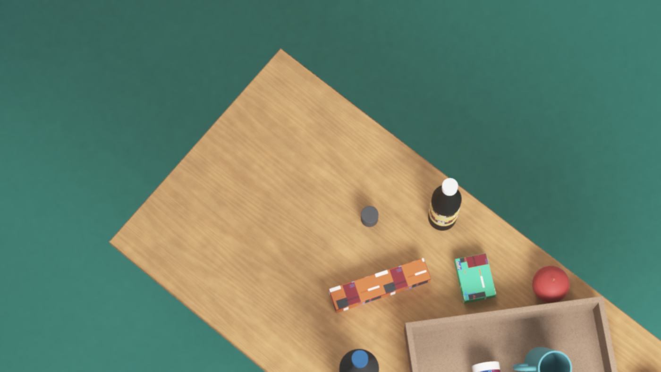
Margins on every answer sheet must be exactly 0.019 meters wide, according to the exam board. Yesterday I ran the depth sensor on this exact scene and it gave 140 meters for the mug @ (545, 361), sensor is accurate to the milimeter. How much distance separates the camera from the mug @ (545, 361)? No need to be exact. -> Roughly 3 meters. The 140 meters figure must have the wrong number or unit.
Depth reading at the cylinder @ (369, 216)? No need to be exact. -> Roughly 3 meters.
